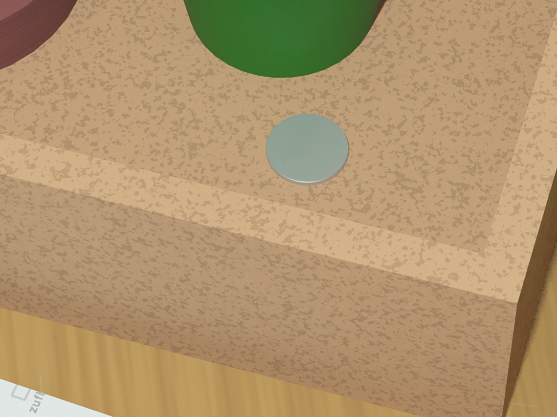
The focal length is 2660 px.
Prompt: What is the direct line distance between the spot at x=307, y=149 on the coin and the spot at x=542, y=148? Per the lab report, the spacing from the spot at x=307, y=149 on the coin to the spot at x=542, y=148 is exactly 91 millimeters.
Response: 91 millimeters

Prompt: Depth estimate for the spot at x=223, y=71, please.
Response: 711 millimeters

